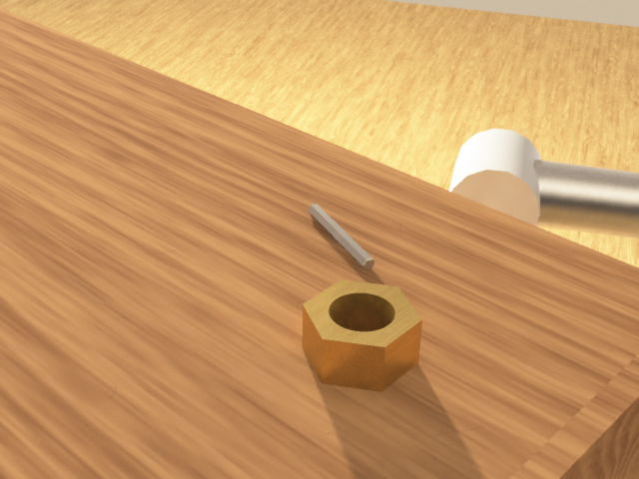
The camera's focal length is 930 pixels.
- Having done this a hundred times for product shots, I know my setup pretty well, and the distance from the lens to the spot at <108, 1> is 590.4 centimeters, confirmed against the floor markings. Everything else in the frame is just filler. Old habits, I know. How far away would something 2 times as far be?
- 1180.8 centimeters
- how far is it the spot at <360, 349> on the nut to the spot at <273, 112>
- about 417.9 centimeters
